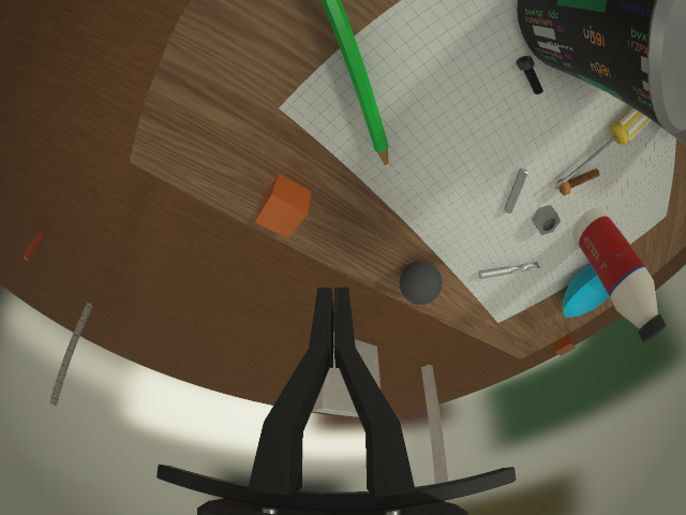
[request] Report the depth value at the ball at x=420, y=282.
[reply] 244 millimeters
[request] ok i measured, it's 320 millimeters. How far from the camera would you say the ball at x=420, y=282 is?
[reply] 320 millimeters
